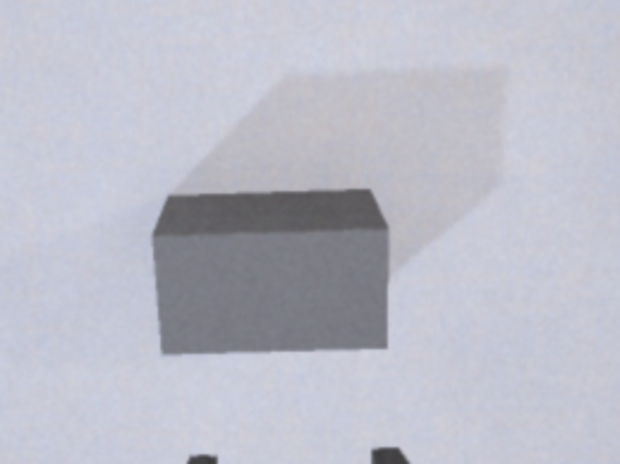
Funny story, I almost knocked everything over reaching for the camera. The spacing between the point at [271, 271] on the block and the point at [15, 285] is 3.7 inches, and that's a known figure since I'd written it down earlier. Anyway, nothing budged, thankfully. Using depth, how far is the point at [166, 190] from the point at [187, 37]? About 1.9 inches.
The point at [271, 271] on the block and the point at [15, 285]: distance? 3.7 inches.
